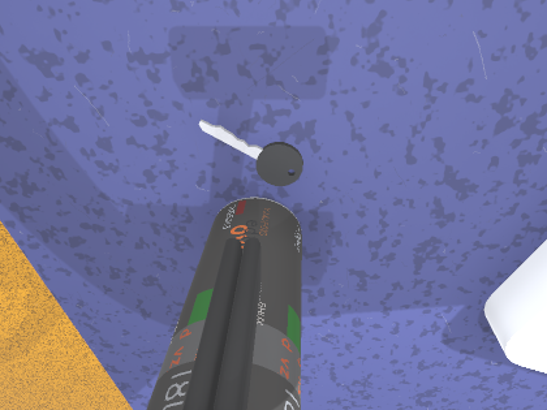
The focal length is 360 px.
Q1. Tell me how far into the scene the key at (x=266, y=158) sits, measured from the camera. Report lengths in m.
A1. 0.186

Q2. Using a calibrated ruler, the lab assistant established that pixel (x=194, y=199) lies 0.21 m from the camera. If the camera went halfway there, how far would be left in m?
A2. 0.105

